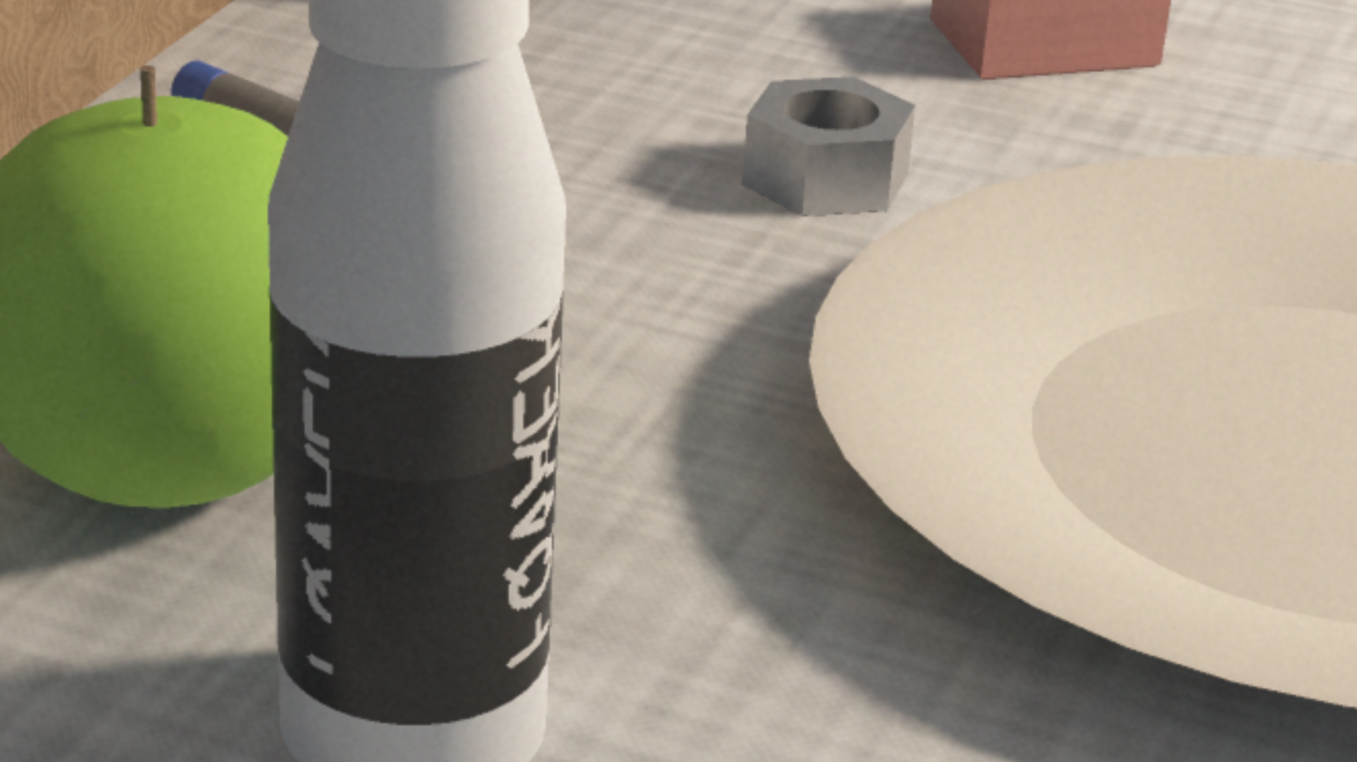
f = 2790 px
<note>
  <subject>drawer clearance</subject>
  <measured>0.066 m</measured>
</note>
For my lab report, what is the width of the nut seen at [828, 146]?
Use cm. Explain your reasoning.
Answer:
Distance ≈ 59.2 cm
Edges: (747, 139), (910, 152)
Apparent span = sqrt((910 - 747)^2 + (152 - 139)^2) = 164 px
Actual span = distance * apparent span / focal length = 59.2 * 164 / 2790 = 3.5 cm
